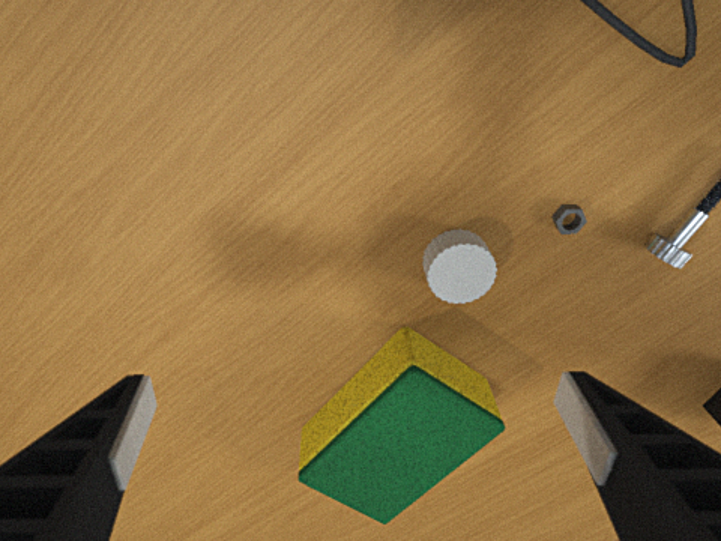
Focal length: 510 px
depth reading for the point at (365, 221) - 0.257 m
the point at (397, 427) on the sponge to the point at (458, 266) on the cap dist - 0.09 m
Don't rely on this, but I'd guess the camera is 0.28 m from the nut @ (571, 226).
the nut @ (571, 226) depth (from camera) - 0.26 m
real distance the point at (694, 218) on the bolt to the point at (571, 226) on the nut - 0.053 m
